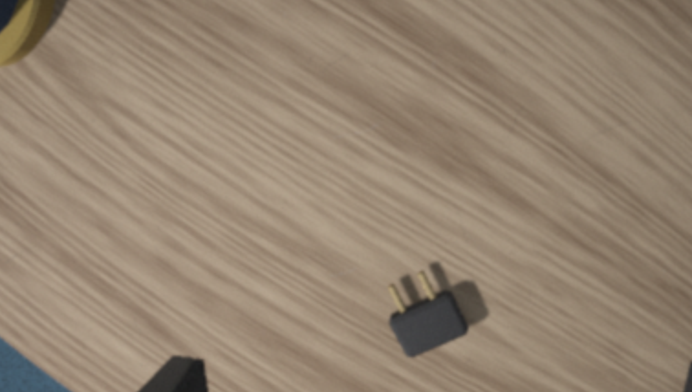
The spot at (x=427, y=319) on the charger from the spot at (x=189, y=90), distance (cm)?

19.2 centimeters

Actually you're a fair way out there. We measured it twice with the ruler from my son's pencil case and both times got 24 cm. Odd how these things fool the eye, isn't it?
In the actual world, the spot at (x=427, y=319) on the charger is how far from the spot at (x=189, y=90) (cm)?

24 centimeters

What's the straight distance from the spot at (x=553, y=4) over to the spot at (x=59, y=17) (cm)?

37.4 centimeters

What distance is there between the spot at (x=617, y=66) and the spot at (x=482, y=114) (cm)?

10.6 centimeters

